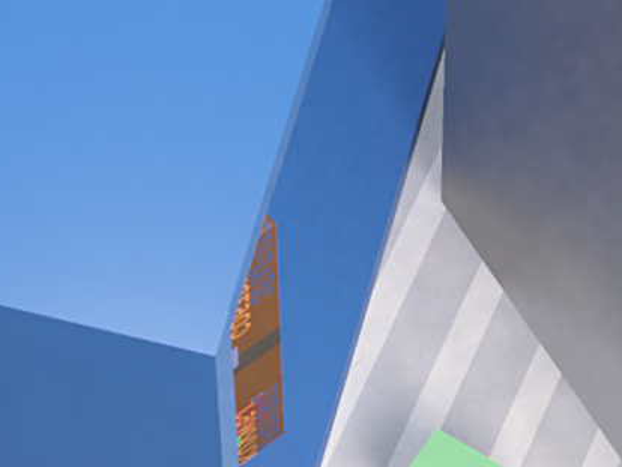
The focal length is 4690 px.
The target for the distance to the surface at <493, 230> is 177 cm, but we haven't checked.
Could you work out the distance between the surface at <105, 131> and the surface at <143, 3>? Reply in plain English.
Estimated: 5 cm.

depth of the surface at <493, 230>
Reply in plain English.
Roughly 180 cm from the viewpoint.

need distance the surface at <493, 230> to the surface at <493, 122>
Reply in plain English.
The distance is about 8 cm.

